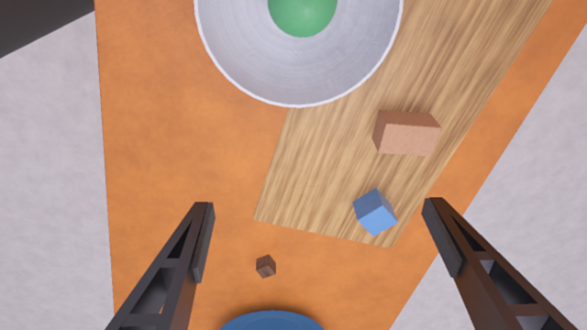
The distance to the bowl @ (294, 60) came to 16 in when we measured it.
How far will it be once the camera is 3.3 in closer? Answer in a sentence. Going by the figure you gave, it's 12.7 in.
